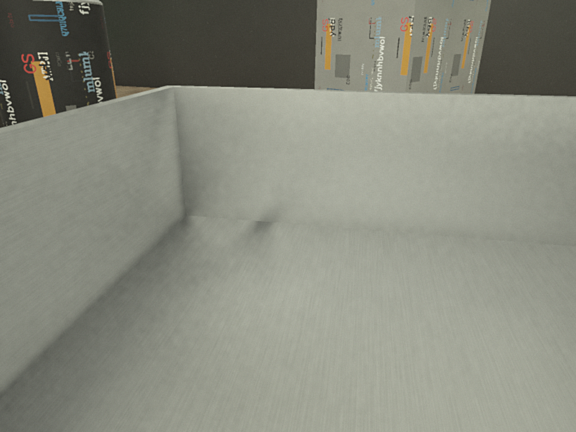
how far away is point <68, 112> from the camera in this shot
Approx. 14.6 centimeters
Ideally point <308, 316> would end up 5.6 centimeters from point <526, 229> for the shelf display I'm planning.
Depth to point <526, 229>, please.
Approx. 21.4 centimeters
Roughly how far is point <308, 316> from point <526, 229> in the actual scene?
Approx. 13.1 centimeters
